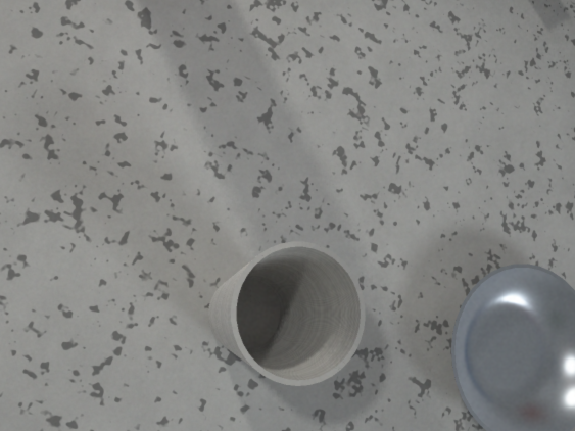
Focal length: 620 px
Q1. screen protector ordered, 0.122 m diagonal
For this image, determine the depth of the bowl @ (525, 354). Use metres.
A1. 0.513 m

